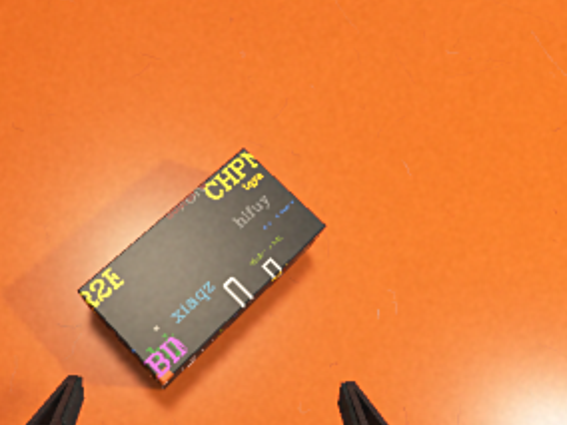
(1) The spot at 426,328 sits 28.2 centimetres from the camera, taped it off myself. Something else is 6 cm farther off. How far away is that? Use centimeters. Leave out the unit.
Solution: 34.2
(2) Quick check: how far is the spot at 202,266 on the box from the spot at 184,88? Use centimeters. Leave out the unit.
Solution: 11.9
